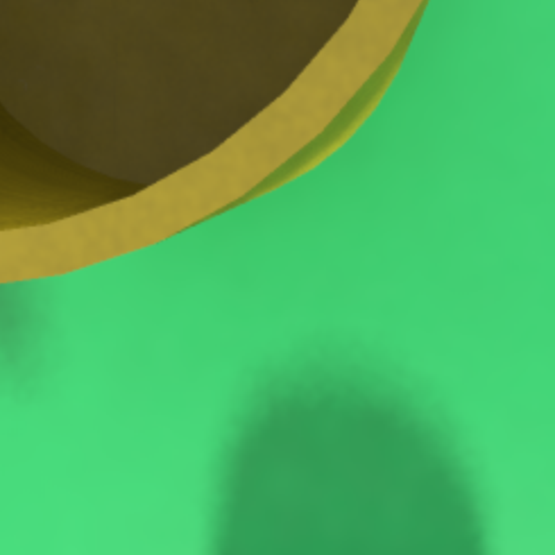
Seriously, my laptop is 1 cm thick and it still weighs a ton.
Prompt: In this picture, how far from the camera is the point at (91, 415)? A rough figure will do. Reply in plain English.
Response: In camera coordinates, the point at (91, 415) has a depth of 17 cm.

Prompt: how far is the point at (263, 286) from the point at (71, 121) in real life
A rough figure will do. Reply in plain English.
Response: Straight-line distance, the point at (71, 121) to the point at (263, 286): 3 cm.

